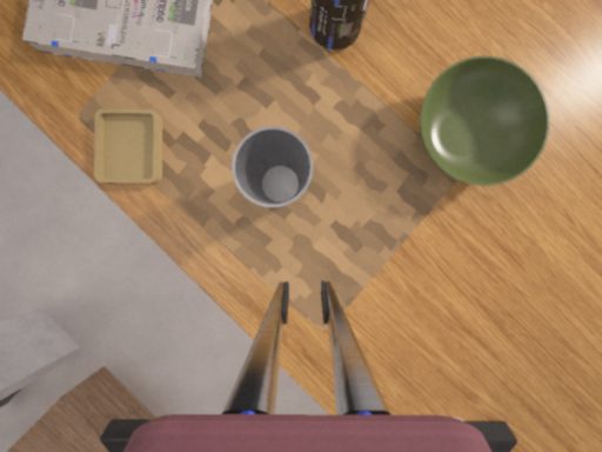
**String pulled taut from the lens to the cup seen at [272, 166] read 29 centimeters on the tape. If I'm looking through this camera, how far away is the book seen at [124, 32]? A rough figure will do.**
28 centimeters

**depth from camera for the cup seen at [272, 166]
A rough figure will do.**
29 centimeters

